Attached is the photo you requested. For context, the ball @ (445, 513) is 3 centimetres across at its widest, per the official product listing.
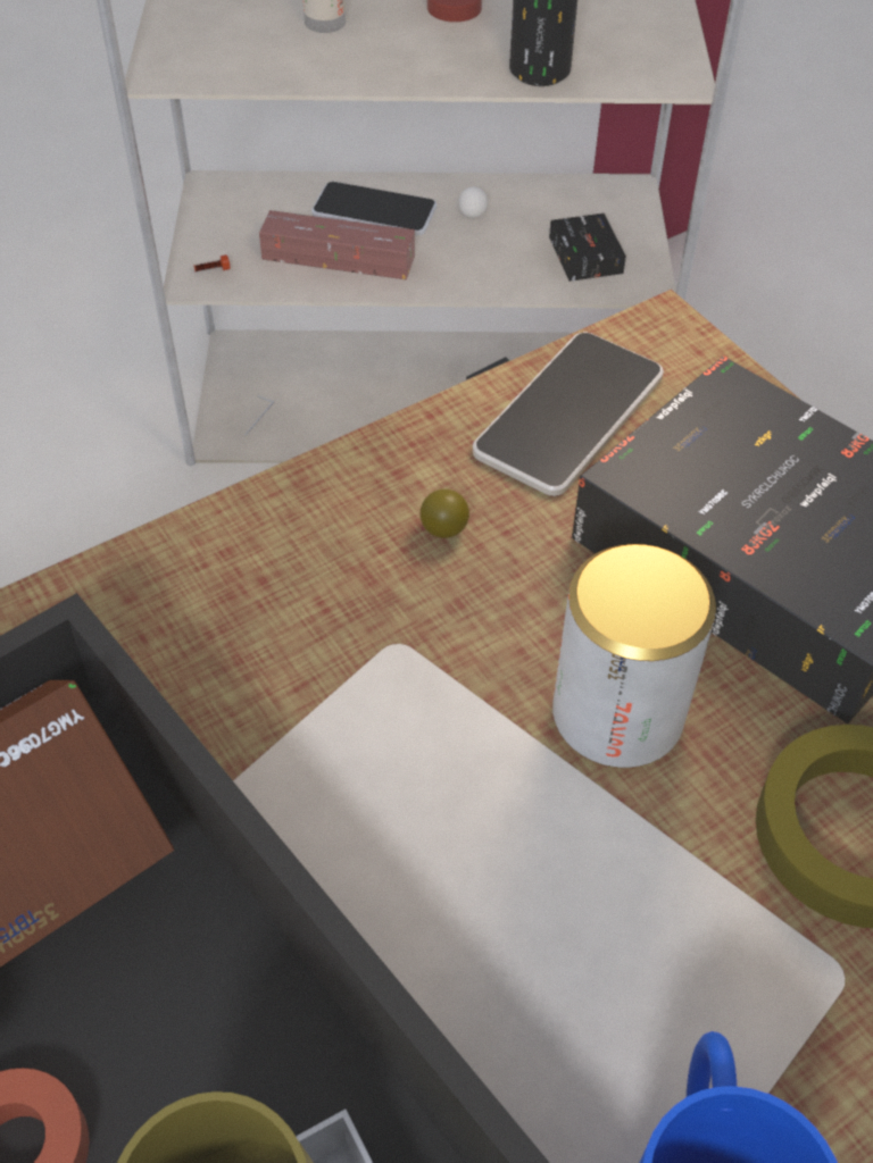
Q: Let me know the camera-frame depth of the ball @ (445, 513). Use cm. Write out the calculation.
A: Physical span ≈ 3.0 cm (as stated)
Opposite edges: (421, 513), (468, 513)
Span in pixels = 468 - 421 = 47 px
Focal length ≈ 1340 px
Depth = focal length × physical span / span in pixels = 1340 × 3.0 / 47 = 85.5 cm
